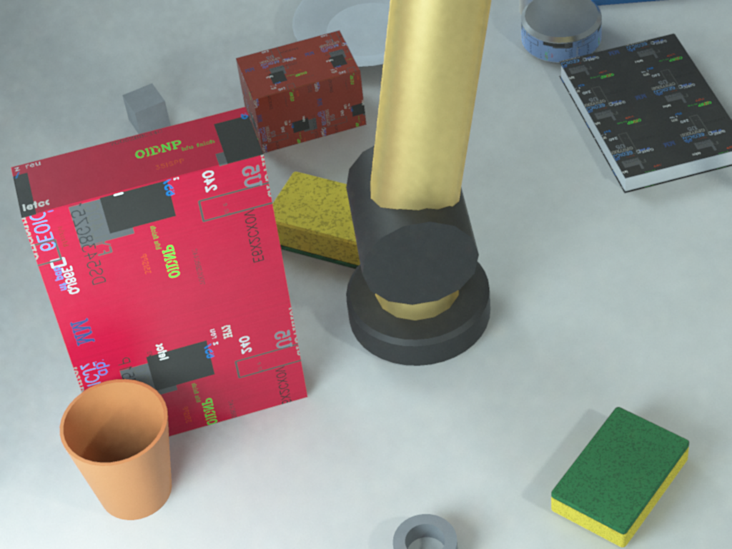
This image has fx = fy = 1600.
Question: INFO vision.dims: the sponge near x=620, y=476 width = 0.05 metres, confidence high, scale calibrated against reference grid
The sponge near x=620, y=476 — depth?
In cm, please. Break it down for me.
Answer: True size ~ 5.0 cm, as given
Endpoints: (583, 449), (657, 501)
Size in the image = sqrt((657 - 583)**2 + (501 - 449)**2) = 90 px
Distance from the camera = focal length * true size / size in the image = 1600 * 5.0 / 90 = 88.9 cm
